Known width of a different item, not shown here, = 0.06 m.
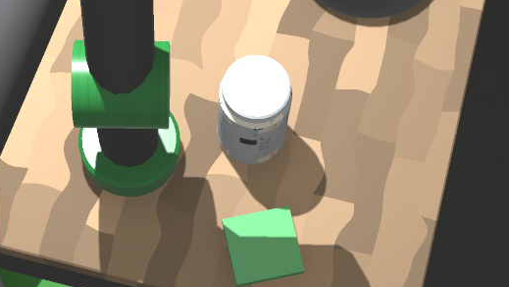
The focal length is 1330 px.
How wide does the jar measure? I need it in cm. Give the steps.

Distance ~ 123.8 cm
Endpoints: (218, 107), (288, 111)
Size in the image = sqrt((288 - 218)**2 + (111 - 107)**2) = 70 px
Real size = distance * size in the image / focal length = 123.8 * 70 / 1330 = 6.5 cm
